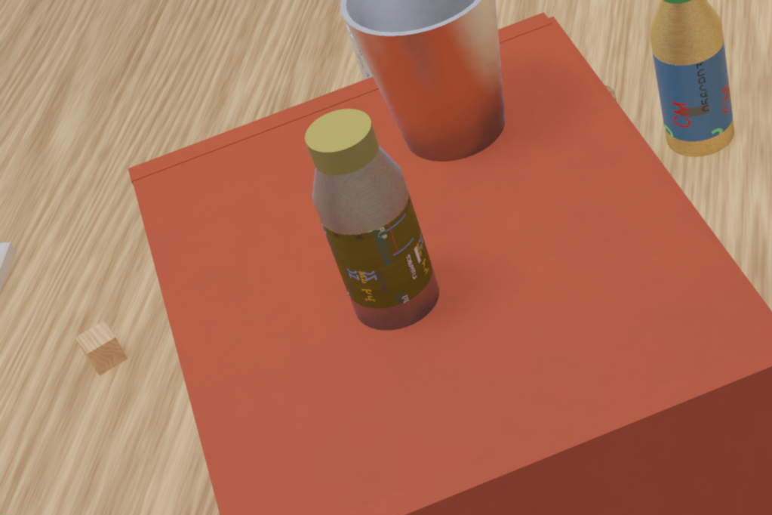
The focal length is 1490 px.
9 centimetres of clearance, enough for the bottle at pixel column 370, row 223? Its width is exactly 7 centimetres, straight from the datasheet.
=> Yes.
